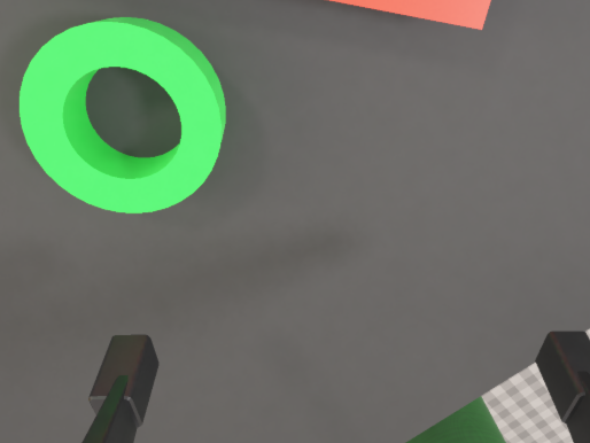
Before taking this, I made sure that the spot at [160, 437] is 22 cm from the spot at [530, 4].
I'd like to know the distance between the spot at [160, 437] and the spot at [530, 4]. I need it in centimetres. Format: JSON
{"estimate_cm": 22}
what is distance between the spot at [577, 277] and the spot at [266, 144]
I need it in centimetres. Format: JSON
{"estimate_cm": 13.6}
